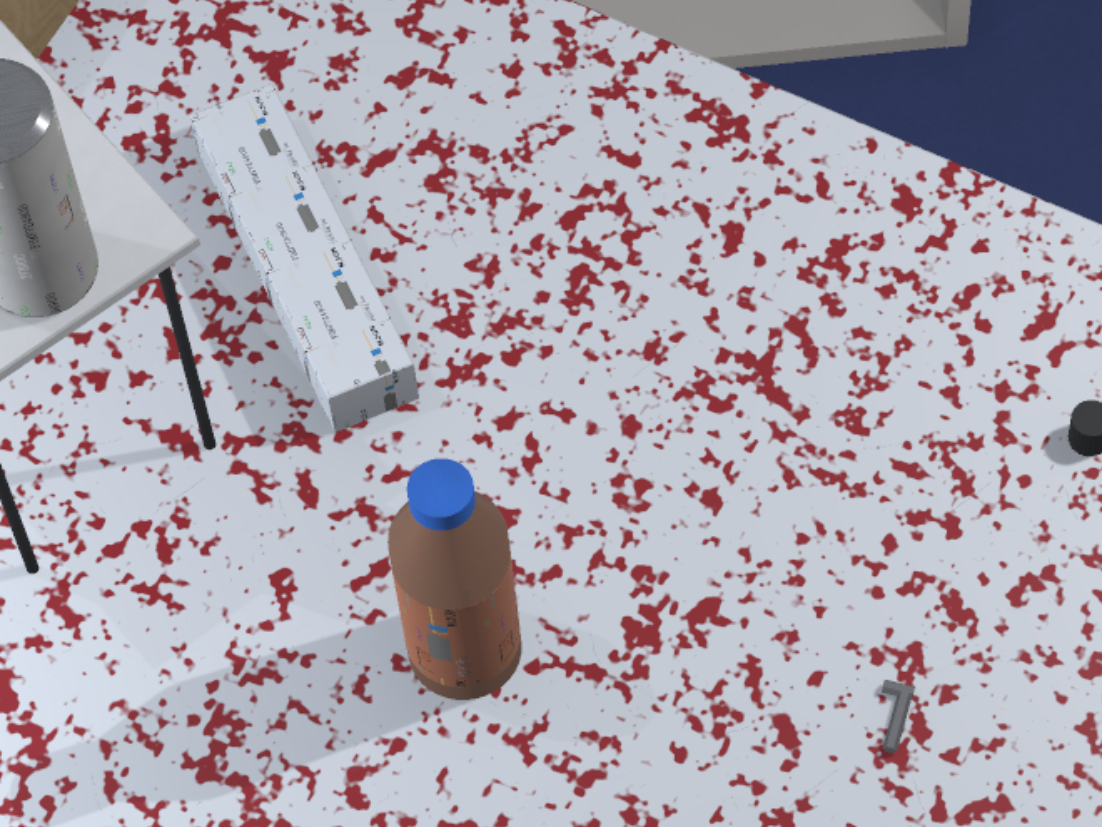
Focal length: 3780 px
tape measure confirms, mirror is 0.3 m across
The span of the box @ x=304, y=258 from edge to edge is 0.05 m.
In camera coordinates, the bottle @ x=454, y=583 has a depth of 1.73 m.
